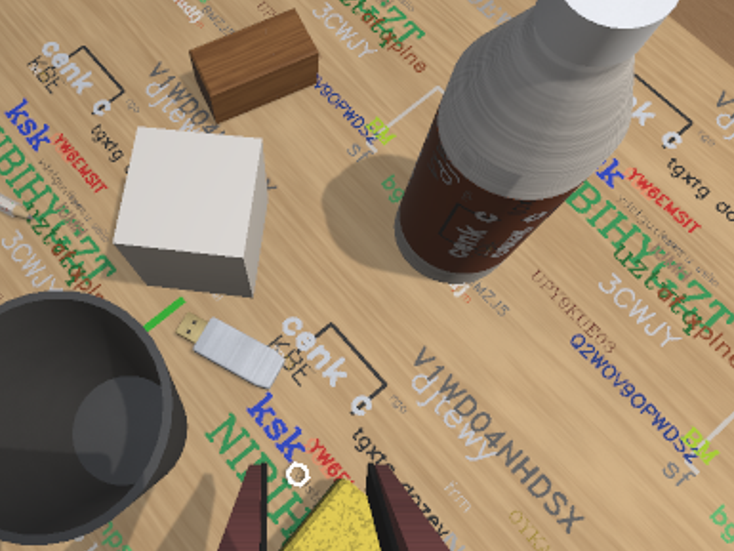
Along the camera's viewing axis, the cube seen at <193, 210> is 22.2 cm out.
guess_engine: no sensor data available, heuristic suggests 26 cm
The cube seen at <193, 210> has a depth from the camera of 22.2 cm.
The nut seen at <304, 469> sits 23.9 cm from the camera.
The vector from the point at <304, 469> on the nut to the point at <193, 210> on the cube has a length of 12.3 cm.
